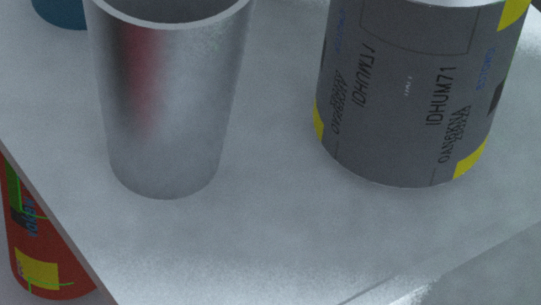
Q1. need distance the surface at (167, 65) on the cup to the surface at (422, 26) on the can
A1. 92 millimeters.

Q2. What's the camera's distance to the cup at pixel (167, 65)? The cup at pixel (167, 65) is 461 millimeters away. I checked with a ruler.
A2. 461 millimeters.

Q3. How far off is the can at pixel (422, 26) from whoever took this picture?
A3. 472 millimeters.

